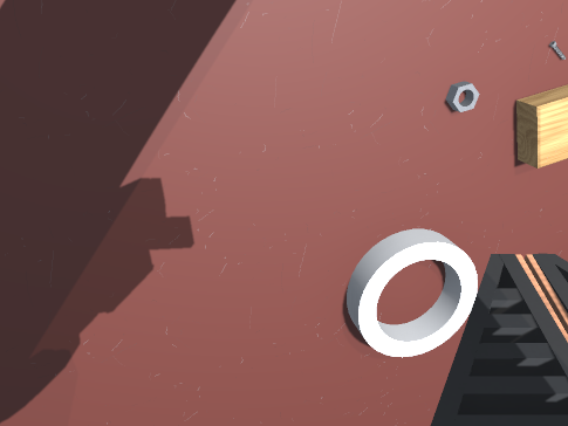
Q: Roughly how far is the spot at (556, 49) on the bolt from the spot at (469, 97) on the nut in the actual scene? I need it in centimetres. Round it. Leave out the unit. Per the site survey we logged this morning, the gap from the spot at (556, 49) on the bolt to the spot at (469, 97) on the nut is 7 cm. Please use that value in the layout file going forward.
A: 7
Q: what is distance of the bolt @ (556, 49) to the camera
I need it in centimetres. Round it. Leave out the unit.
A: 36
